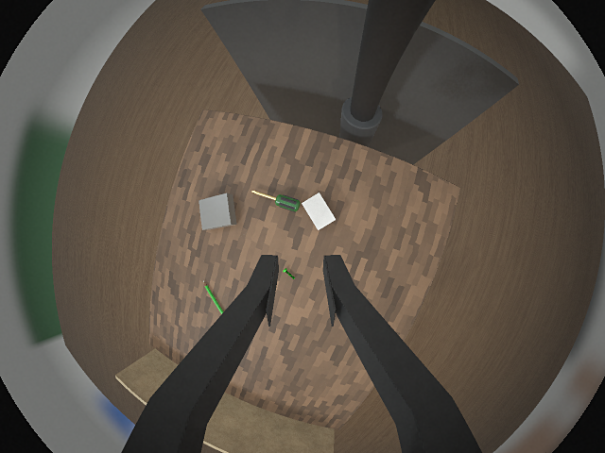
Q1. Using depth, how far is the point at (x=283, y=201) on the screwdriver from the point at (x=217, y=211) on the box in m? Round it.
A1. 0.14 m

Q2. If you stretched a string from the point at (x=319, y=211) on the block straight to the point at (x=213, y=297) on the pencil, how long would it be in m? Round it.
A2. 0.32 m

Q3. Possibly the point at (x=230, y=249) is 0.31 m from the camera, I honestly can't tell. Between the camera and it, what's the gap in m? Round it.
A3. 0.45 m

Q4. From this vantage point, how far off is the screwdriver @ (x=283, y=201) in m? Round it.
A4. 0.41 m

